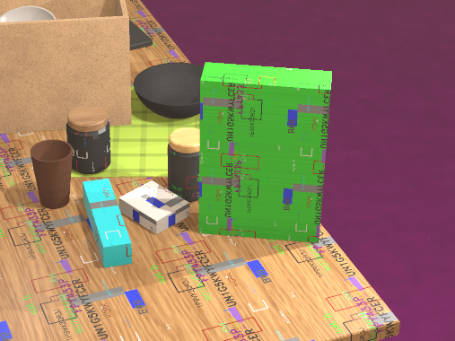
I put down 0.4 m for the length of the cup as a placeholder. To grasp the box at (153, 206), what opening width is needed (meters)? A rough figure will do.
The physical width of the box at (153, 206) comes out to 0.1 m.

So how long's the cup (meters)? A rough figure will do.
The span of the cup along its longest direction is 0.1 m.

